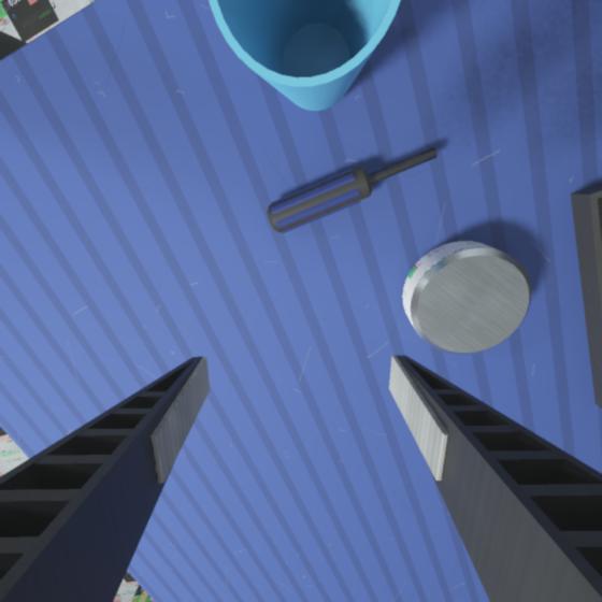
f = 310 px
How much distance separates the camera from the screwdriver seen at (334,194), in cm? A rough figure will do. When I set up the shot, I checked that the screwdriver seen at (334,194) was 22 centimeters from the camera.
22 centimeters

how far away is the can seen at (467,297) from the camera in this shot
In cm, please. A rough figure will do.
about 23 centimeters

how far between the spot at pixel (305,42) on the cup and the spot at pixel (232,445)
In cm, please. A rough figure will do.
about 37 centimeters

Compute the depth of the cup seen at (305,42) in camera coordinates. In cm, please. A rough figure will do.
about 20 centimeters

